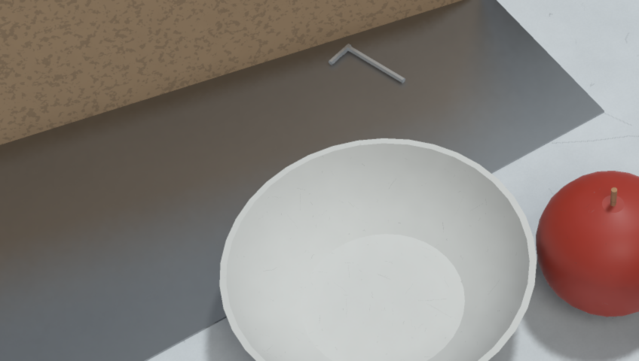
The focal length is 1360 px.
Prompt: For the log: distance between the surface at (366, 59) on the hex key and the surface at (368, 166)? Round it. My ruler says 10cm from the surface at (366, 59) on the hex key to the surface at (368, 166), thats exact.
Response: 10cm

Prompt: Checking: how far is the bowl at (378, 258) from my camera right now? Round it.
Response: around 68cm

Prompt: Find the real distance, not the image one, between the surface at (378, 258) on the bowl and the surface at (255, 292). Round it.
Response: around 7cm

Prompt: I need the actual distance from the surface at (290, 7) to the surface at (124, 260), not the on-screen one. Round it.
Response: around 17cm

